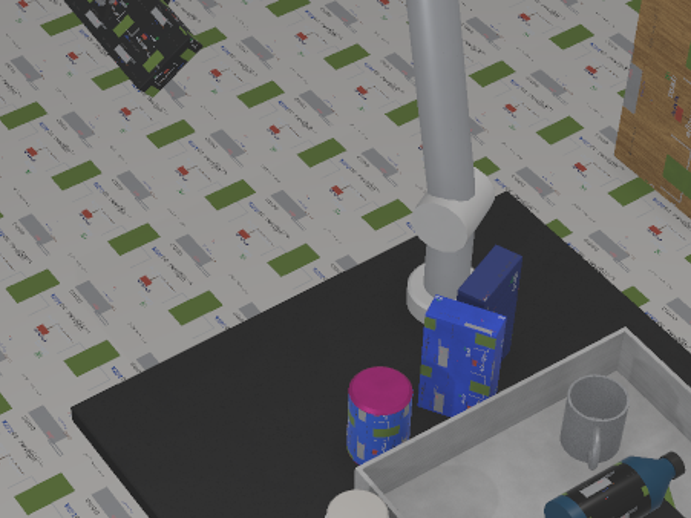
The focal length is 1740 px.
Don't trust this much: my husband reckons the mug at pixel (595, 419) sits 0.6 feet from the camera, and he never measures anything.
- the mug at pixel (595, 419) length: 0.3 feet
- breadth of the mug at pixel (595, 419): 0.2 feet
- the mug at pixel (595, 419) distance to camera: 6.6 feet
